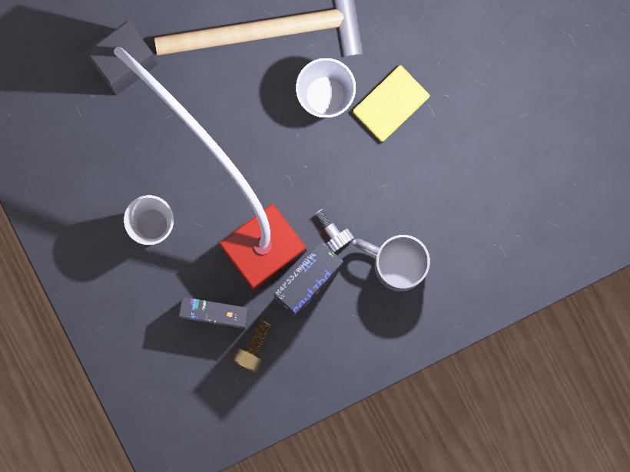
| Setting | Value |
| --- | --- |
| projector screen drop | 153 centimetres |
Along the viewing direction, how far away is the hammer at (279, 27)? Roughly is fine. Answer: 465 centimetres
